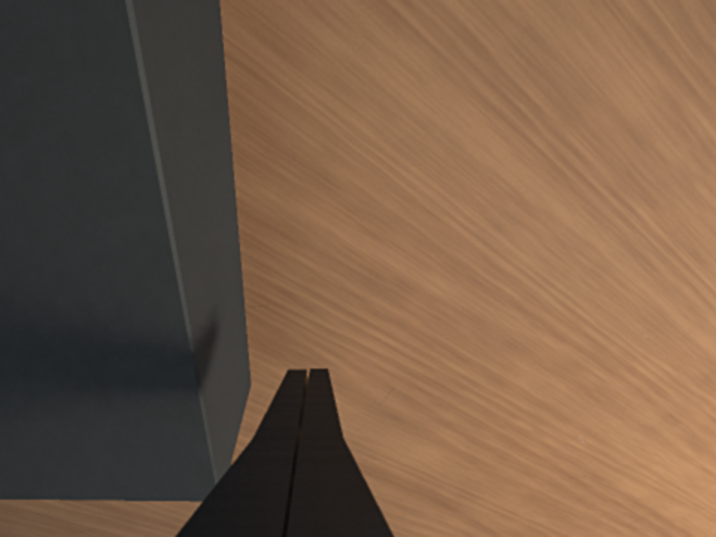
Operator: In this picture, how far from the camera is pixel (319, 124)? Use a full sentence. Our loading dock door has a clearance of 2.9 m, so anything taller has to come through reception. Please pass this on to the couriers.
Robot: Seen from the camera, pixel (319, 124) lies at a depth of 0.135 m.
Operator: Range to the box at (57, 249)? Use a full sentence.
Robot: The distance between the lens and the box at (57, 249) is 0.09 m.
